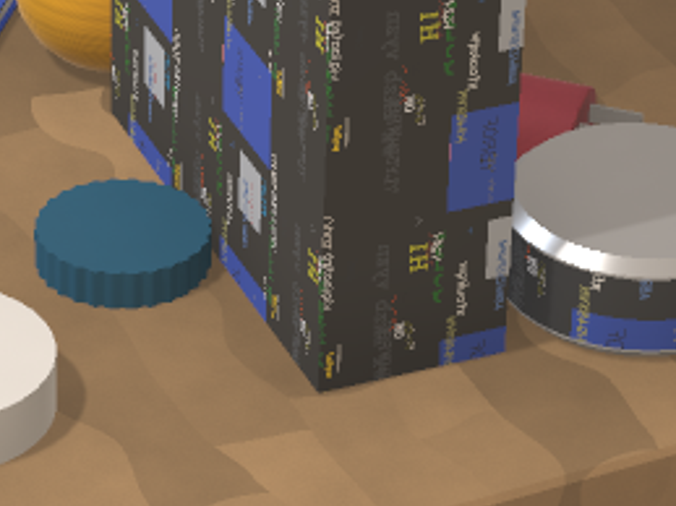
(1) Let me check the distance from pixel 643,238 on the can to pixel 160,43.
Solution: about 0.6 ft
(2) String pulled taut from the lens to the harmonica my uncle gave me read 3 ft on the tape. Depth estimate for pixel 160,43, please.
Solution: about 4.6 ft
